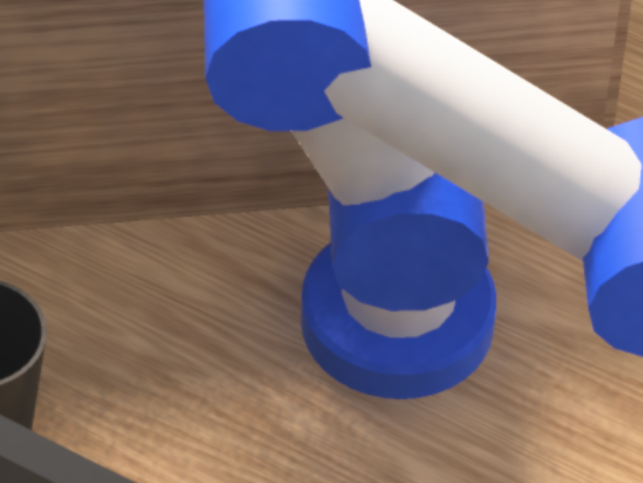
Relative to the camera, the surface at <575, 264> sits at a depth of 2.28 m.
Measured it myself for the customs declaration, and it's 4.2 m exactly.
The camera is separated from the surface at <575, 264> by 4.2 m.
